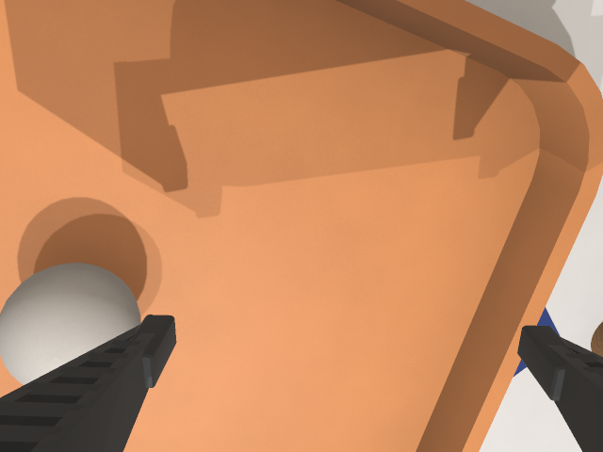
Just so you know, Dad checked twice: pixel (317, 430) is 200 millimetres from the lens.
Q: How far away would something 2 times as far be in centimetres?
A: That comes to 40 cm.
